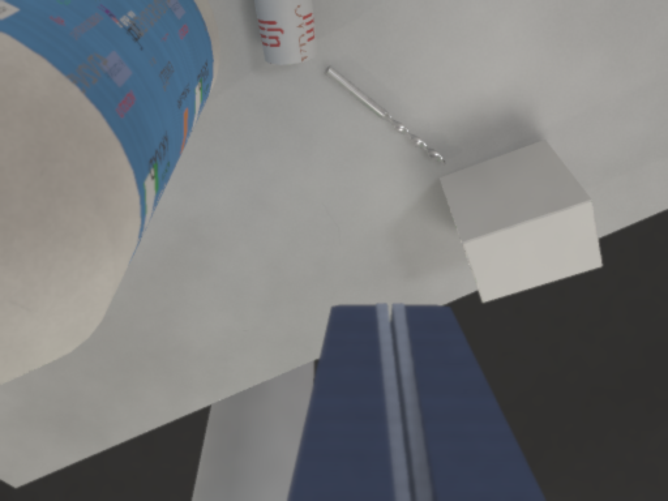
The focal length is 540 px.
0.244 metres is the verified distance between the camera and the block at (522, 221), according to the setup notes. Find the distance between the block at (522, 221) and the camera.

0.244 metres.

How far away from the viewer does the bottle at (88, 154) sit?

0.12 metres.

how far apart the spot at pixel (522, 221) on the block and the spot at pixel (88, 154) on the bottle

0.186 metres.

